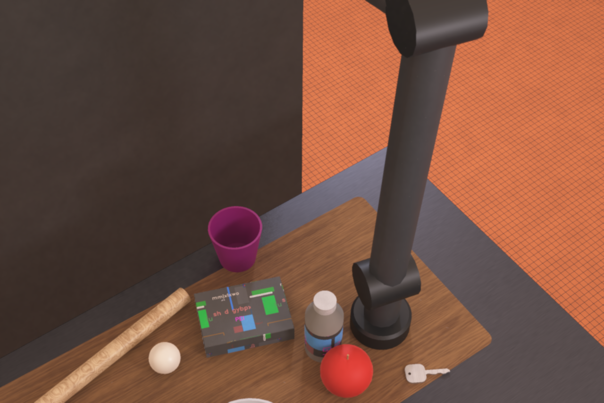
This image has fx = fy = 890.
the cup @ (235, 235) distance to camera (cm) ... 134.5
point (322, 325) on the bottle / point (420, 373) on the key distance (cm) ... 16.3
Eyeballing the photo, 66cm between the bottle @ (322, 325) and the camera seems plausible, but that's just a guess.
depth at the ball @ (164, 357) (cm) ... 119.2
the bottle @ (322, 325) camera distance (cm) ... 116.5
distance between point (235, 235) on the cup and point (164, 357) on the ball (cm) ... 23.6
